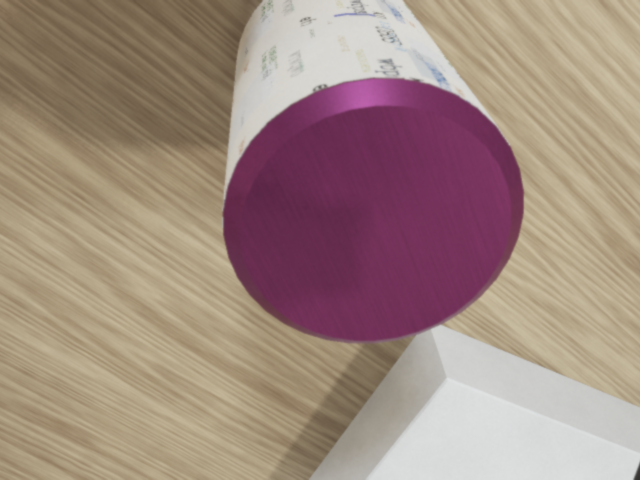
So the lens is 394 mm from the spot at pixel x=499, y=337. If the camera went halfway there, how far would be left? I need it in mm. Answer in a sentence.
That comes to 197 mm.
